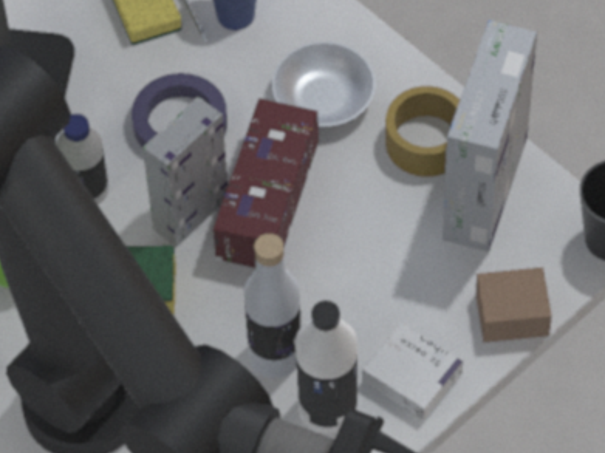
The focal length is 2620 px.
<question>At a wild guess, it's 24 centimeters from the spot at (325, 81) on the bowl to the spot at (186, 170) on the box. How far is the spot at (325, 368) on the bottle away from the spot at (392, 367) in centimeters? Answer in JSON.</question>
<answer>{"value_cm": 15}</answer>
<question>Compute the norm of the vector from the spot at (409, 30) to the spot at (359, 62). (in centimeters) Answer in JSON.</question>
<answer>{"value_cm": 102}</answer>
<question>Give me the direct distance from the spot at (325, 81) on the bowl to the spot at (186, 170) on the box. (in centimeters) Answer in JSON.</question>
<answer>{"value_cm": 29}</answer>
